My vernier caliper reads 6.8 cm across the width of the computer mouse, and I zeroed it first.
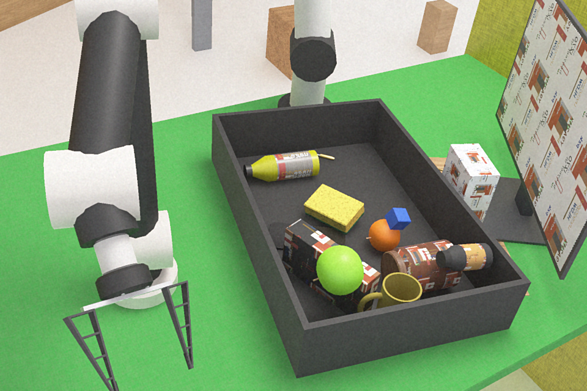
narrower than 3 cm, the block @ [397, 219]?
no
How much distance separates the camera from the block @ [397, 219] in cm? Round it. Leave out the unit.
118
